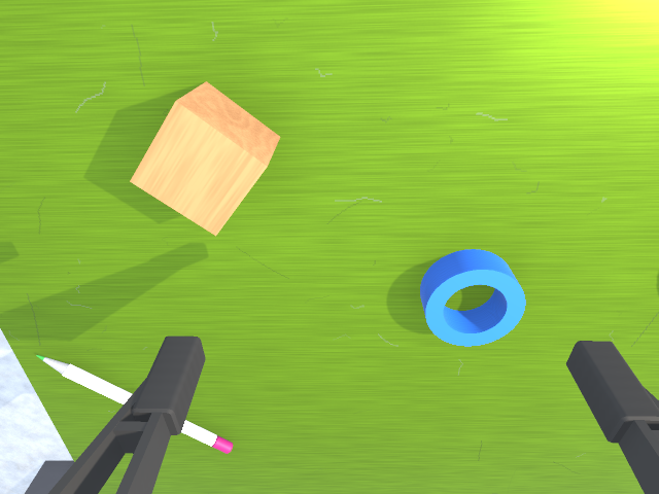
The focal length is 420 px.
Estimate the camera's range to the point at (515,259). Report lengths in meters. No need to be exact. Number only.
0.22
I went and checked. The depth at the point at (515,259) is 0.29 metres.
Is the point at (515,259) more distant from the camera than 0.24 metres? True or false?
true
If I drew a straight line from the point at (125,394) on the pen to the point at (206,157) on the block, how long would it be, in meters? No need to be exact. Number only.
0.26
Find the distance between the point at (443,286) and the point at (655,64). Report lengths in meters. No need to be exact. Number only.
0.17
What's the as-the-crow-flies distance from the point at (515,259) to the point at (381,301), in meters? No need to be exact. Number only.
0.1
